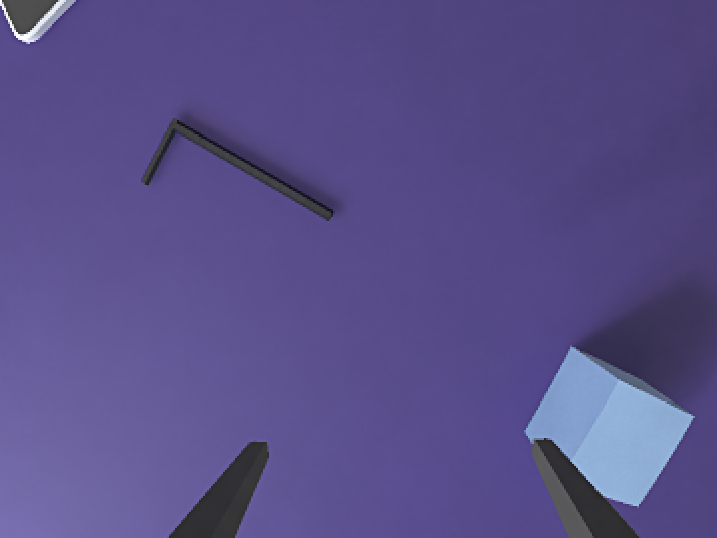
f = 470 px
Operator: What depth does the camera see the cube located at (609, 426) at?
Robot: 13.4 centimetres
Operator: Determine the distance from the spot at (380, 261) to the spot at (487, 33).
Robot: 9.7 centimetres
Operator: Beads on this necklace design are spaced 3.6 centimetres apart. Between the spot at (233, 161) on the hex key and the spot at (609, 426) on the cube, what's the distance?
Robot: 16.1 centimetres
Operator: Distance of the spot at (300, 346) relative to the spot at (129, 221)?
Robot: 8.5 centimetres
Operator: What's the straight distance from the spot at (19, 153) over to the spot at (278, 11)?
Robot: 13.1 centimetres
